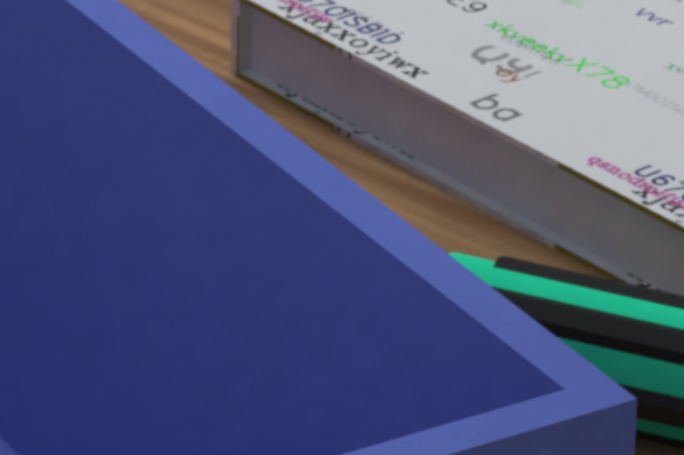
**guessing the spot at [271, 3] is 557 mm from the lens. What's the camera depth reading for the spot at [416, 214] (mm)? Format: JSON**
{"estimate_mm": 720}

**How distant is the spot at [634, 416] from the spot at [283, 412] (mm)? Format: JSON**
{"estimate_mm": 70}

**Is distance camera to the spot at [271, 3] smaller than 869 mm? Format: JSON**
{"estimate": true}

